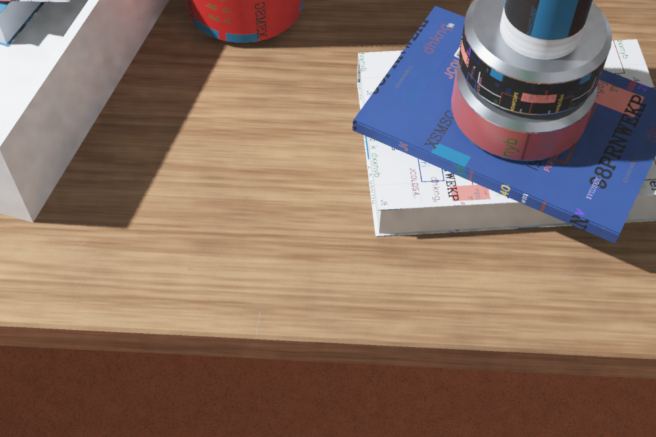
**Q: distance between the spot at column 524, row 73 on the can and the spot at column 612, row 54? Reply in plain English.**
Somewhere around 14.8 centimetres.

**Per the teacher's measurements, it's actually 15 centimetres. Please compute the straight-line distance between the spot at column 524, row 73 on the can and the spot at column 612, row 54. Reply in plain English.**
15 centimetres

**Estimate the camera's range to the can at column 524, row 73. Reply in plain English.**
51.9 centimetres from the camera.

